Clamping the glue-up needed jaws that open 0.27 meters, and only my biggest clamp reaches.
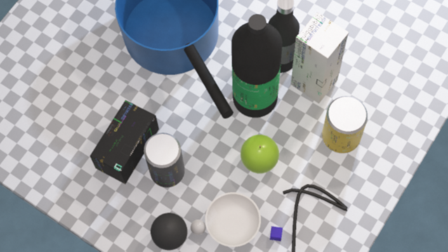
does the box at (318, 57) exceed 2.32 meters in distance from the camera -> no
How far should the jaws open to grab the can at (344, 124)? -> about 0.07 meters
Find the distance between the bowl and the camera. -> about 1.63 meters
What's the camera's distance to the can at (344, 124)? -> about 1.59 meters
